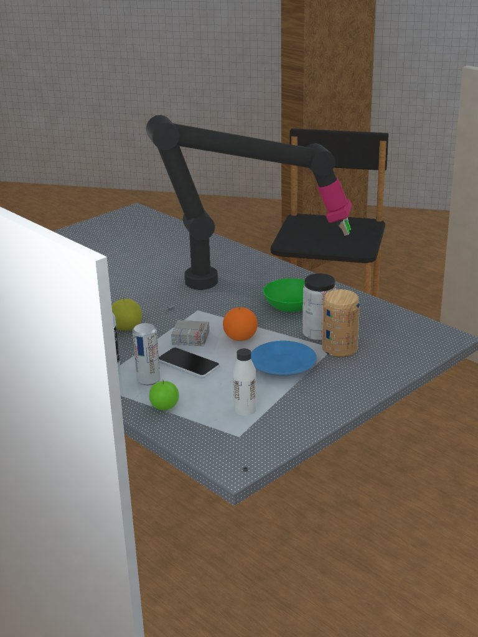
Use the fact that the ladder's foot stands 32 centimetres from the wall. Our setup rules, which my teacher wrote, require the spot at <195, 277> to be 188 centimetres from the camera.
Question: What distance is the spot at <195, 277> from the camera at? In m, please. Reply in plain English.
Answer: Depth: 2.5 m.

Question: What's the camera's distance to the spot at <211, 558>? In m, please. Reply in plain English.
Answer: Looks like 2.91 m.

